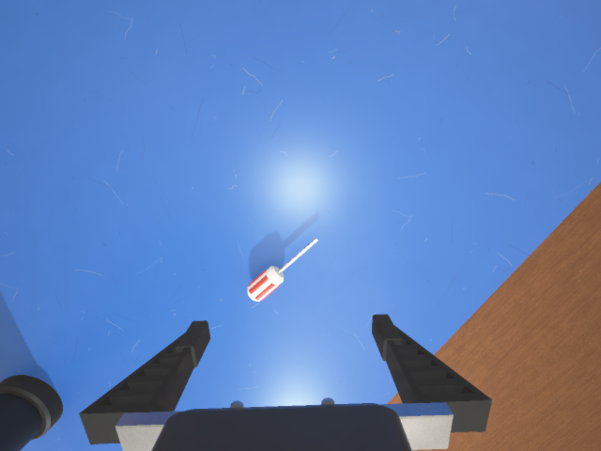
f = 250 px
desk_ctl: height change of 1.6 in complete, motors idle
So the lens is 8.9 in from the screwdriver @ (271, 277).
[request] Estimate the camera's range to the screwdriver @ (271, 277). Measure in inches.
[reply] 8.9 in.
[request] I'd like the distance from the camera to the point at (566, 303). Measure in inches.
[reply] Approximately 39.4 in.
